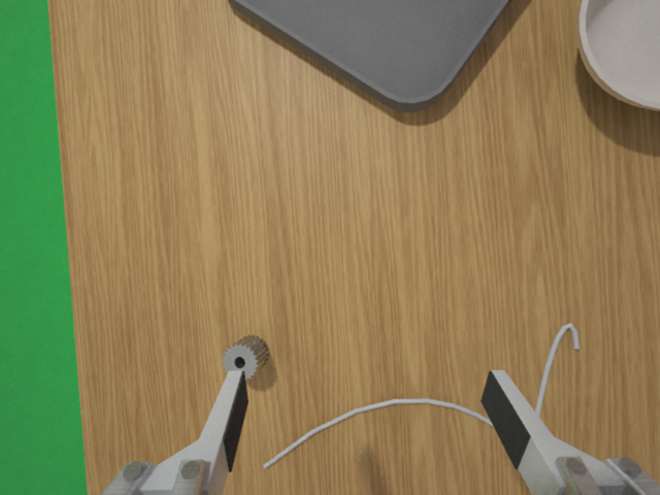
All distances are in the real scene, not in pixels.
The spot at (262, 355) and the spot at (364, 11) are 0.252 m apart.
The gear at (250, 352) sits 0.231 m from the camera.
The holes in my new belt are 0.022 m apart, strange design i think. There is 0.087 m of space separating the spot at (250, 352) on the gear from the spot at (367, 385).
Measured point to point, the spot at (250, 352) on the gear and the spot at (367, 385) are 0.087 m apart.
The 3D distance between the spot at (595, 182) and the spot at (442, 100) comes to 0.109 m.
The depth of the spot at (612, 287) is 0.208 m.
